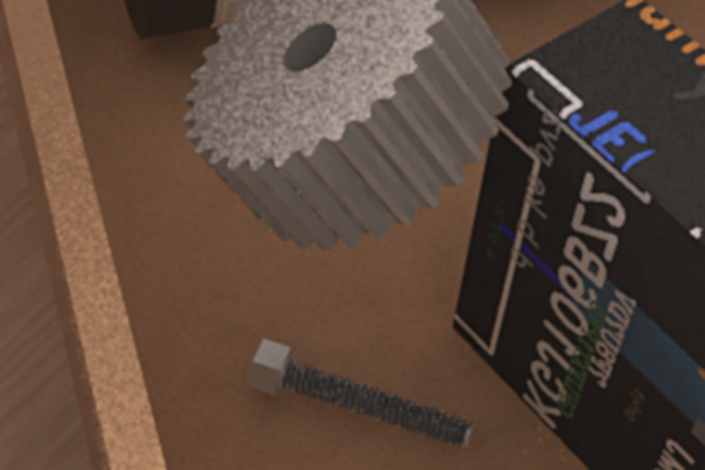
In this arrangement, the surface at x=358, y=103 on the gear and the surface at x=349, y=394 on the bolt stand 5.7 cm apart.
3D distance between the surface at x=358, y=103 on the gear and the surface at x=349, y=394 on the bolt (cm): 5.7
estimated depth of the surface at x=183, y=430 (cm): 21.3
